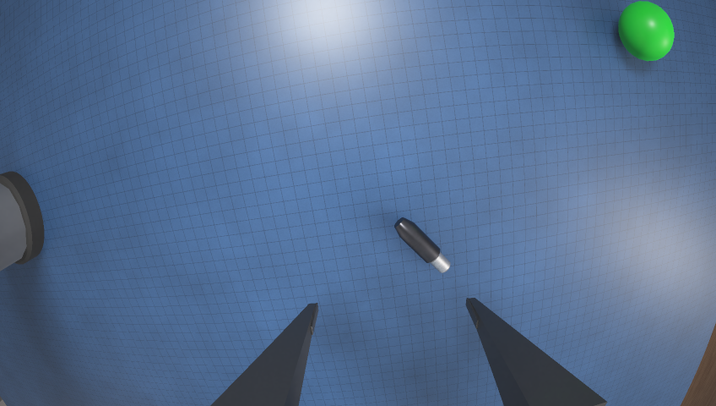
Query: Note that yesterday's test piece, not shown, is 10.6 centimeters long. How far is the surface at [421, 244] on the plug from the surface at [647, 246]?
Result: about 20.8 centimeters
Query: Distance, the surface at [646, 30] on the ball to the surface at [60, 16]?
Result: about 43 centimeters
